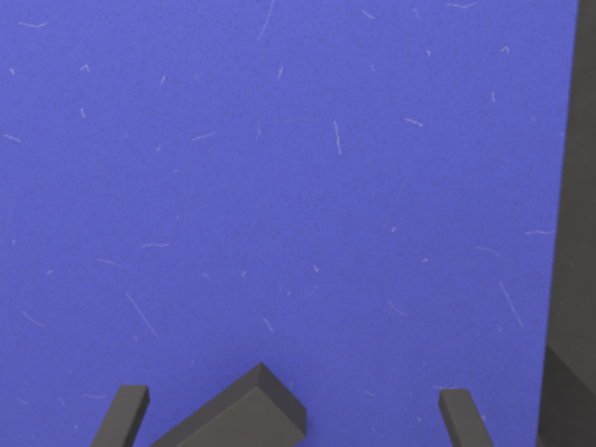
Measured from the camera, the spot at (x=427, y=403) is 322mm away.
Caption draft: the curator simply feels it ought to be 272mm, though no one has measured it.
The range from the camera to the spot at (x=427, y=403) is 322mm.
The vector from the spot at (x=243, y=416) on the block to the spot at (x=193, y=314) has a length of 67mm.
